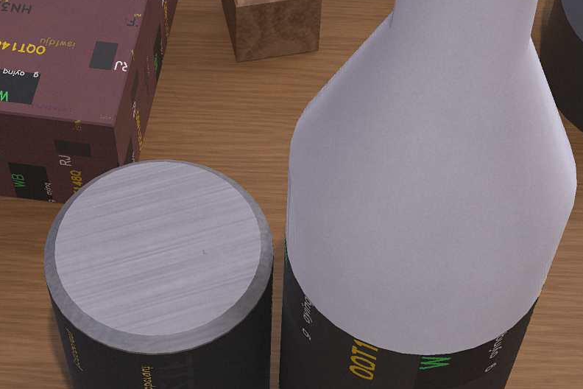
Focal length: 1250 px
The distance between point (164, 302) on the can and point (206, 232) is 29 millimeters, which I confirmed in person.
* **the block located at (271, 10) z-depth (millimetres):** 570
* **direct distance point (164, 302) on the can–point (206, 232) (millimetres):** 29
